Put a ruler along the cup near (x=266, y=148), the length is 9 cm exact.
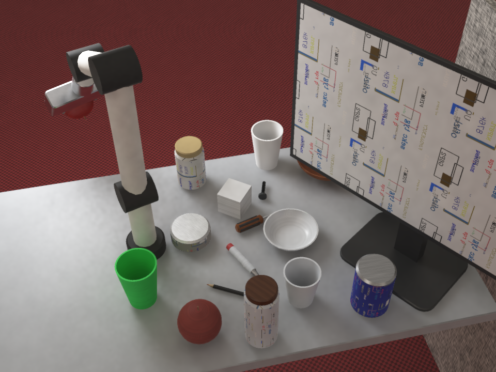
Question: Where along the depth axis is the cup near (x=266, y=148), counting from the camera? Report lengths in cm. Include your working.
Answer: True size = 9.0 cm (from the question)
Opposite edges: (267, 120), (267, 170)
Apparent size = 170 - 120 = 50 px
Focal length: about 640 px
Depth = focal length * true size / apparent size = 640 * 9.0 / 50 = 115.2 cm
